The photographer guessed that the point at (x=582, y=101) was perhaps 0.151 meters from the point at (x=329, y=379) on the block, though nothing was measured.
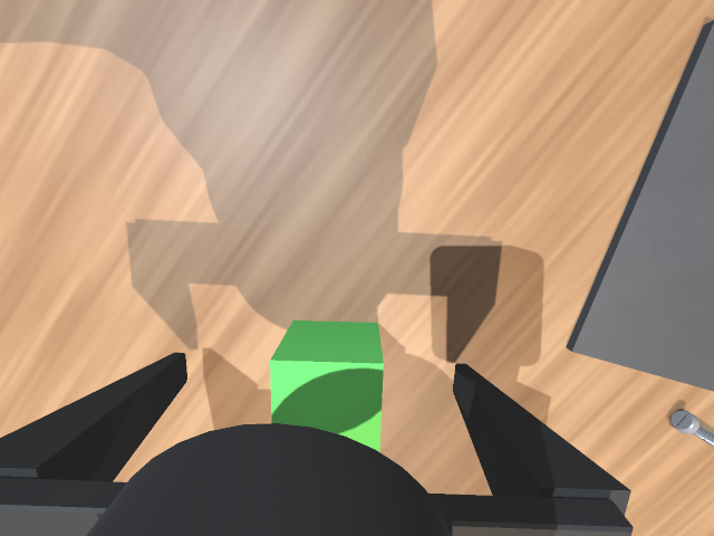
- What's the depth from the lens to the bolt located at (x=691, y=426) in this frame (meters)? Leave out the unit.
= 0.12
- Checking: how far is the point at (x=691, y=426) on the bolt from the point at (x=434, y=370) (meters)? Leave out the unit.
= 0.089
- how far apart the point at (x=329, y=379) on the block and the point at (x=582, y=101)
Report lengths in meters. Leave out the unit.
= 0.113
